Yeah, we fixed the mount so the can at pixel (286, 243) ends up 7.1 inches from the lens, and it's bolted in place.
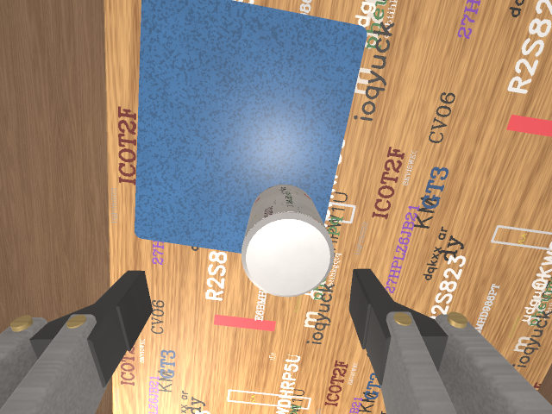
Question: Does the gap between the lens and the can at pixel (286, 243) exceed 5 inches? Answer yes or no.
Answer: yes

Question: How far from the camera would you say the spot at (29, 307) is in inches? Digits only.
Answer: 34.4

